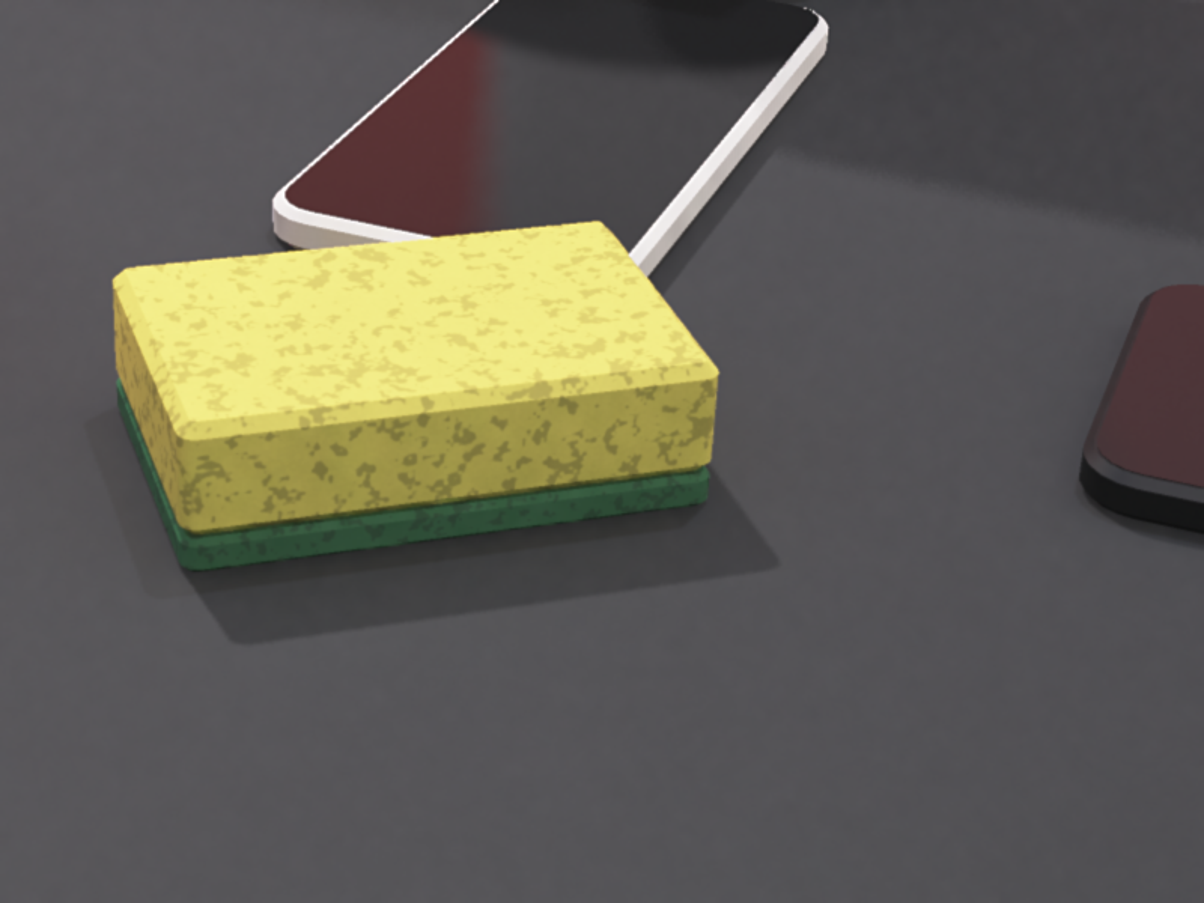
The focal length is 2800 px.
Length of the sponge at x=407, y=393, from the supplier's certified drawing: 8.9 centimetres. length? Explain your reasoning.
Actual size = 8.9 cm (your figure)
Answer: 8.9 cm
